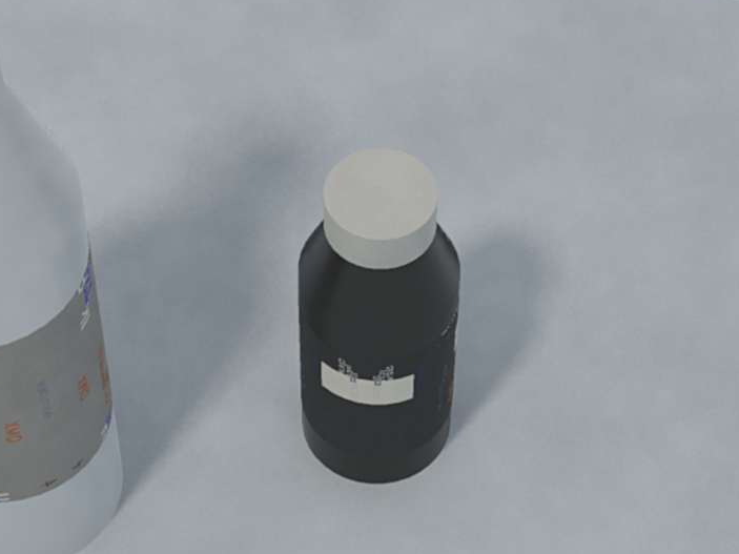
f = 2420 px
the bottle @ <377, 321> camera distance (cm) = 64.7
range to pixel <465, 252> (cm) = 76.2
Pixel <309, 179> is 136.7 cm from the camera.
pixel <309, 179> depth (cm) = 136.7
